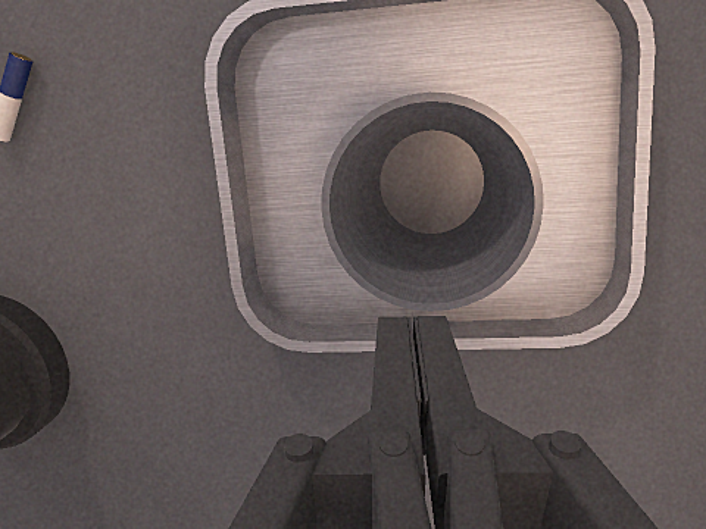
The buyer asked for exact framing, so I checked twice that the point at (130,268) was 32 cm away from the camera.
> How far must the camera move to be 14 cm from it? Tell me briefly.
That would be 18 cm.
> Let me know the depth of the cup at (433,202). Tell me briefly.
The depth is 28 cm.
